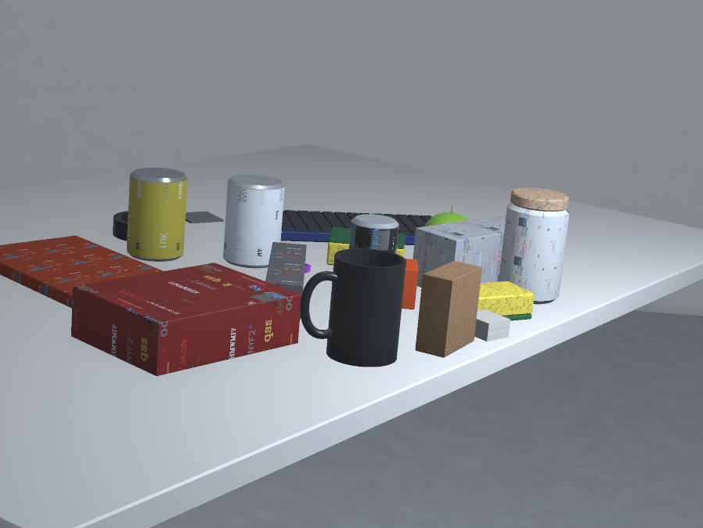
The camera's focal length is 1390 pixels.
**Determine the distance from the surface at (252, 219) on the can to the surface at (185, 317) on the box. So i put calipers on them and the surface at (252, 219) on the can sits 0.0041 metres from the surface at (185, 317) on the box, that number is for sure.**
I think there's been a mix-up: it looks like 0.41 metres, not 0.0041 metres.

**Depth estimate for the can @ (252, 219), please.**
1.79 metres.

